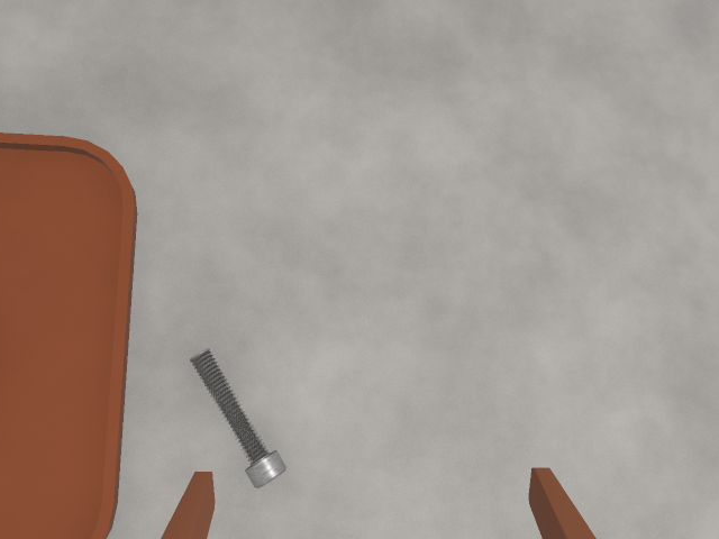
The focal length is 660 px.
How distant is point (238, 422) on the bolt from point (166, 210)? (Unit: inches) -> 4.8 inches
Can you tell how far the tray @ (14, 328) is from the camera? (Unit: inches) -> 13.2 inches
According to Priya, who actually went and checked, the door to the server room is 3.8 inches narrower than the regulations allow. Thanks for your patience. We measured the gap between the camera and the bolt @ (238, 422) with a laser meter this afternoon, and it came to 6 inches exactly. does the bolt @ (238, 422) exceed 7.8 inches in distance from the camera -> no
